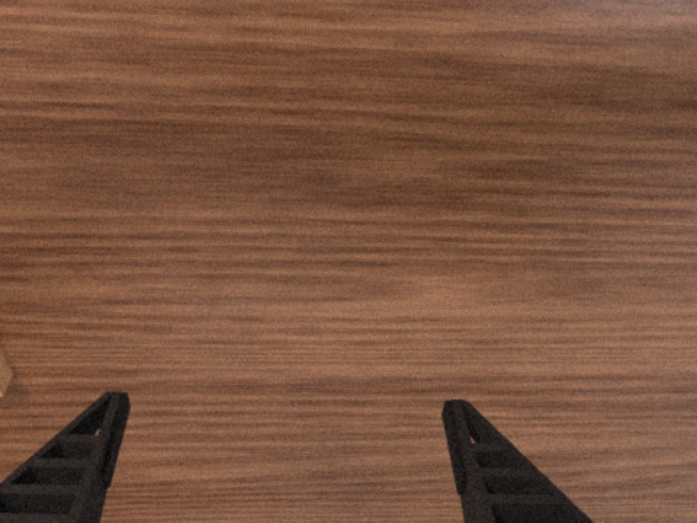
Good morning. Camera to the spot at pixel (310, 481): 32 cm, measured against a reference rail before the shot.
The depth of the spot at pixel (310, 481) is 32 cm.
